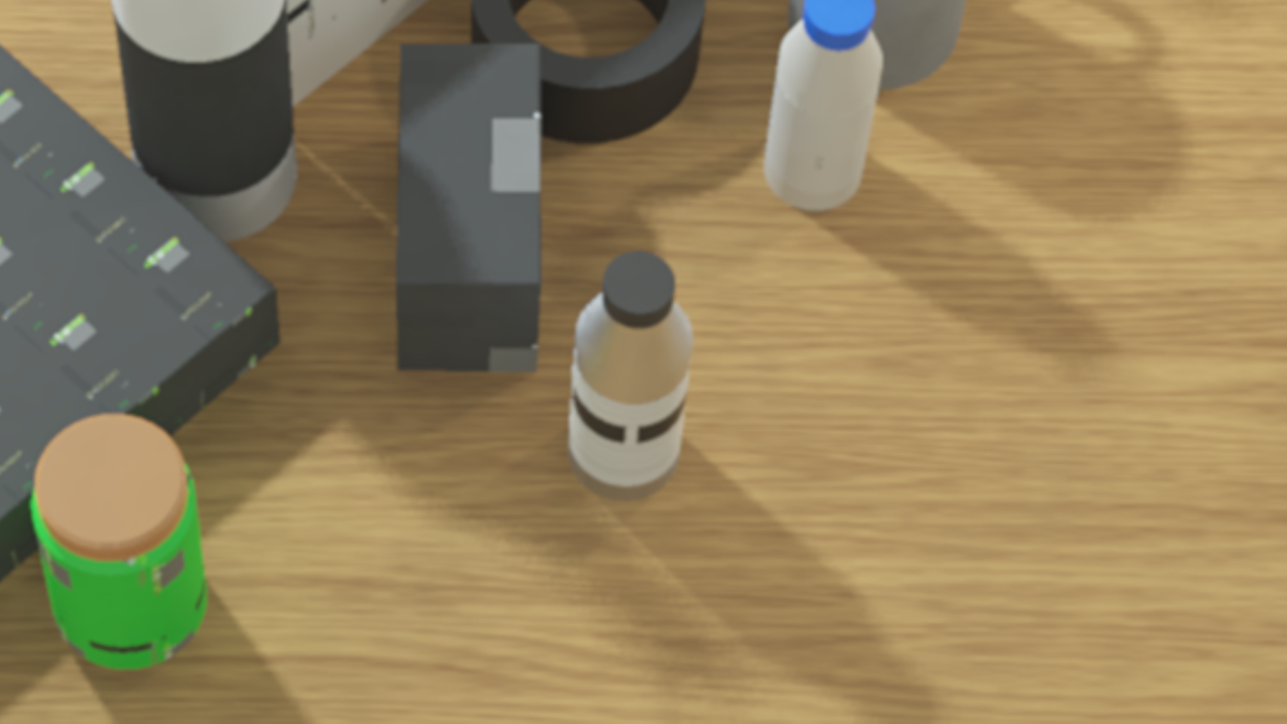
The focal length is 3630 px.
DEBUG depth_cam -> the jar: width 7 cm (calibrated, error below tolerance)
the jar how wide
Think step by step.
Real size = 7.0 cm (given)
So the width is 7.0 cm.
